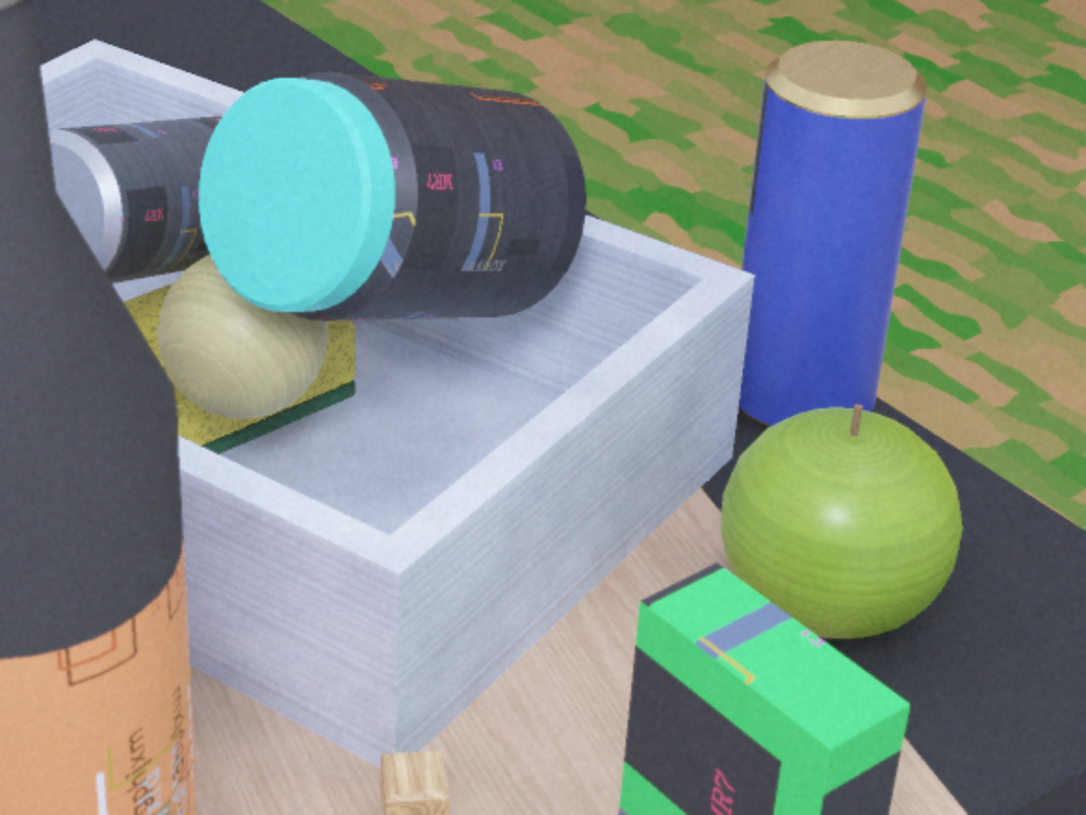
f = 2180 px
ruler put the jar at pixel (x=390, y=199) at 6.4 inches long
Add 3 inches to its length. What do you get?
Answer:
9.4 inches.
